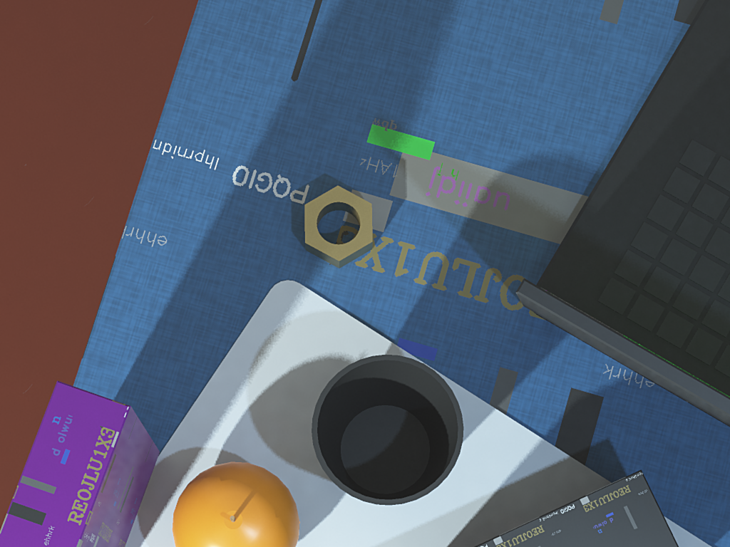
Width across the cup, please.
0.08 meters.
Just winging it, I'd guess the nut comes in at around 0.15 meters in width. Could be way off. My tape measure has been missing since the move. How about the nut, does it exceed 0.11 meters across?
No.
